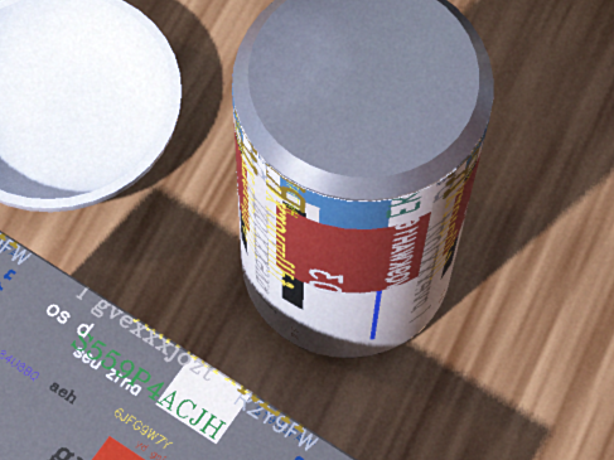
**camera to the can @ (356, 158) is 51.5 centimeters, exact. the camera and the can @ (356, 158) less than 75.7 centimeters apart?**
Yes.

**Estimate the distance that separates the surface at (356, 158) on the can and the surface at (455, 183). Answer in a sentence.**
I get 3.9 centimeters.

